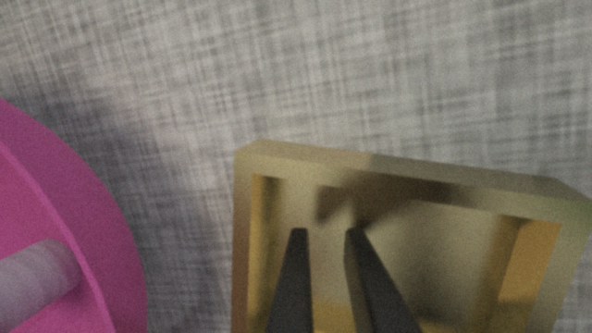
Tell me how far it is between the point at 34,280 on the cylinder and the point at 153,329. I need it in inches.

~2.5 inches.

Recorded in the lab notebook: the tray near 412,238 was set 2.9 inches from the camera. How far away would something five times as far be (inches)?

14.5 inches.

